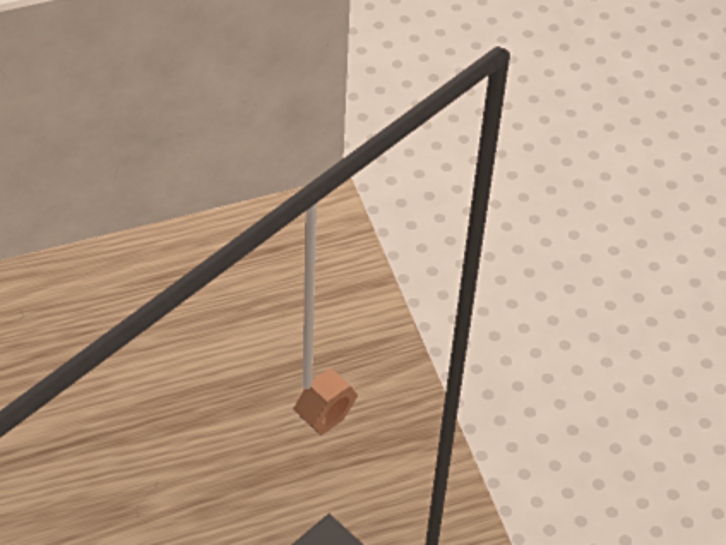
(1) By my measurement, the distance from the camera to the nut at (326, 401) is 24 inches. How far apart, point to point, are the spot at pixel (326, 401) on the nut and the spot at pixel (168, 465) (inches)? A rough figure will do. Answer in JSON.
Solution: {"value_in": 15}
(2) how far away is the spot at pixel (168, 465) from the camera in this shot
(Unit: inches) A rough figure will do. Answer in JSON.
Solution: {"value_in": 38}
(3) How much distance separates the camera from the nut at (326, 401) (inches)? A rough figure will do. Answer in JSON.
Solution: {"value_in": 24}
